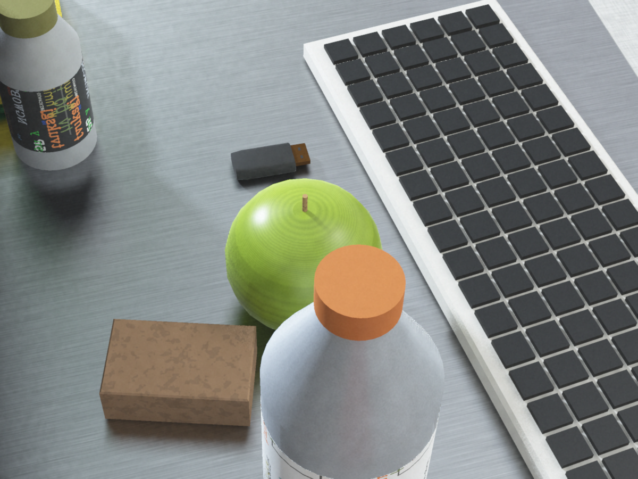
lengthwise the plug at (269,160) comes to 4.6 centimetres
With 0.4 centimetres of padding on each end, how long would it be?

5.4 centimetres

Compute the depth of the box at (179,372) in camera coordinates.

57.6 centimetres

